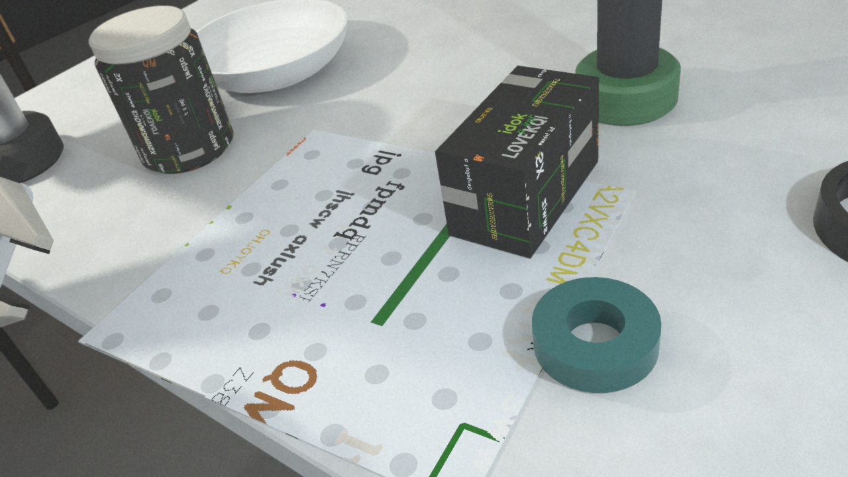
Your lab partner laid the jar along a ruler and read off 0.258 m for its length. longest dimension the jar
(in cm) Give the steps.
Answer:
Real size ≈ 25.8 cm (as stated)
No estimate is needed, so the answer is 25.8 cm.
